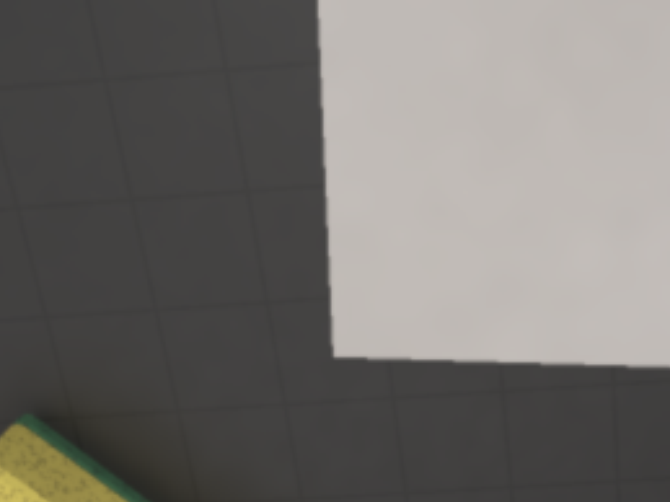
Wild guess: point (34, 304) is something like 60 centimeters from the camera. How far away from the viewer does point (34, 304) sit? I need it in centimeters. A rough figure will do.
34 centimeters
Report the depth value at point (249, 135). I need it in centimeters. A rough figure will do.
32 centimeters
